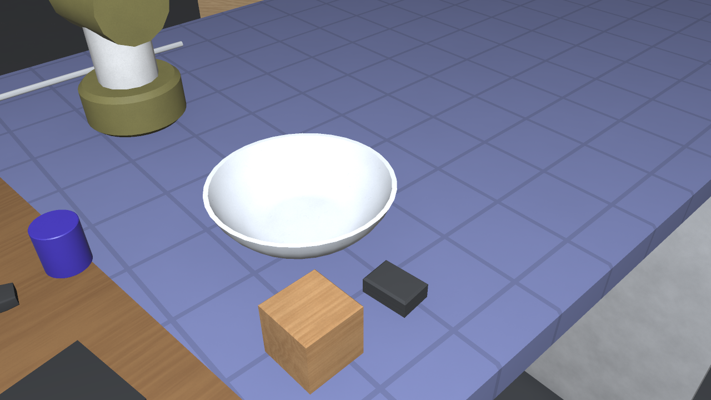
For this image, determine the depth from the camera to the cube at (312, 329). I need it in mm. The distance between the lens and the cube at (312, 329) is 273 mm.
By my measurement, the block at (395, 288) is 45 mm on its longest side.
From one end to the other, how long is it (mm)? The span of the block at (395, 288) along its longest direction is 45 mm.
